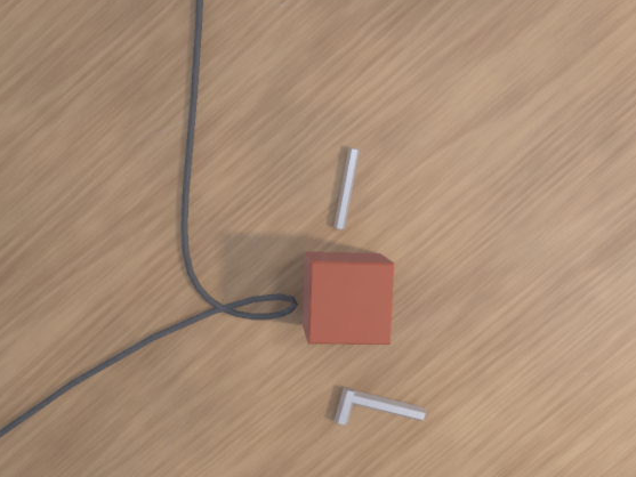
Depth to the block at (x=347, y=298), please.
0.282 m
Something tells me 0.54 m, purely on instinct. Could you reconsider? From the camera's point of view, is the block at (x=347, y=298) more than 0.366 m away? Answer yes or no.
No
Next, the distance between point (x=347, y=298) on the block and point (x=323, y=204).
0.051 m
